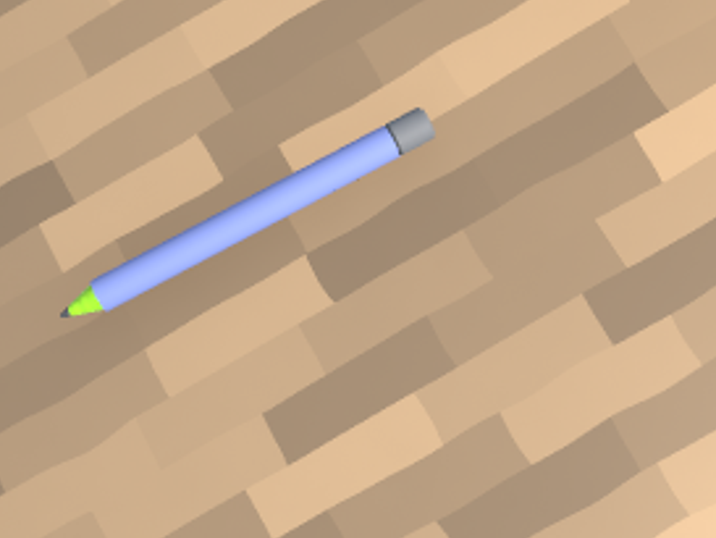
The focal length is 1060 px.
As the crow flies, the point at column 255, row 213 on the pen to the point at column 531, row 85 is 9.2 centimetres.
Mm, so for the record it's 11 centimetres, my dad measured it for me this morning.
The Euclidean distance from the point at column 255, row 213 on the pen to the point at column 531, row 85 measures 11 centimetres.
